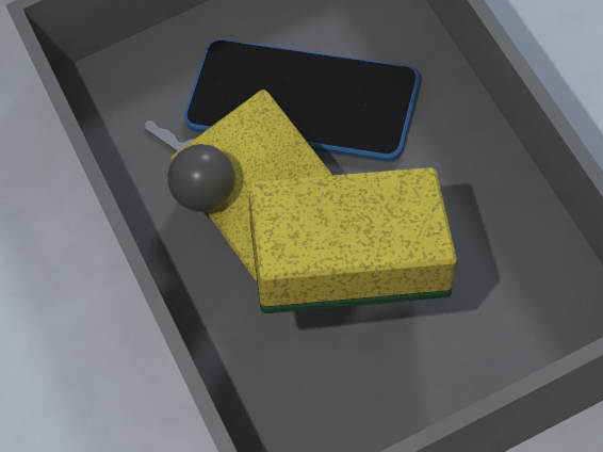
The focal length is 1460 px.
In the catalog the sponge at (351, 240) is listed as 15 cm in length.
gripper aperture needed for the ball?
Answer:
5.4 cm.
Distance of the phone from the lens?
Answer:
130.5 cm.
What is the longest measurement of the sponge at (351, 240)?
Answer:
15 cm.
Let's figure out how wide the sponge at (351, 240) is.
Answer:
10.4 cm.
